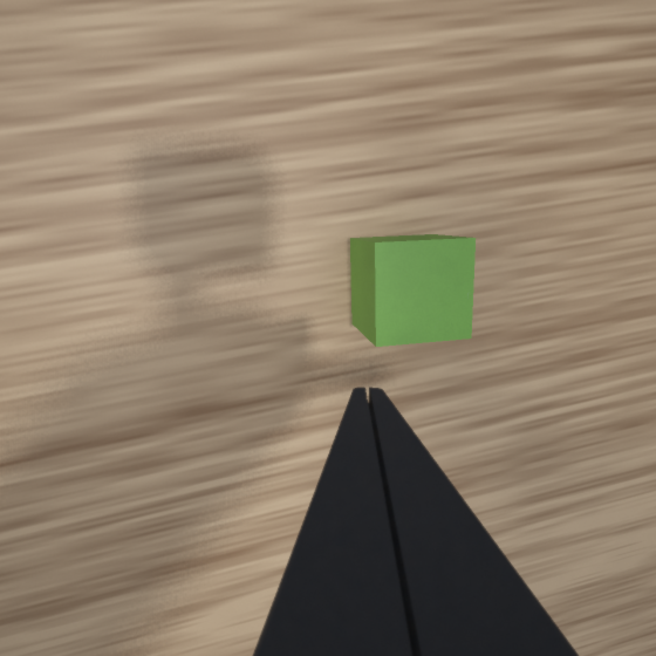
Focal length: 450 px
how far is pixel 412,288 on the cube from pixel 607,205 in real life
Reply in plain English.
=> Somewhere around 0.119 m.
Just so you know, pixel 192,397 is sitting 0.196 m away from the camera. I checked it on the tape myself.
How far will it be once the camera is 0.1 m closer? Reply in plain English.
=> It works out to 0.096 m.
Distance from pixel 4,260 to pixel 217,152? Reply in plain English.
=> 0.09 m
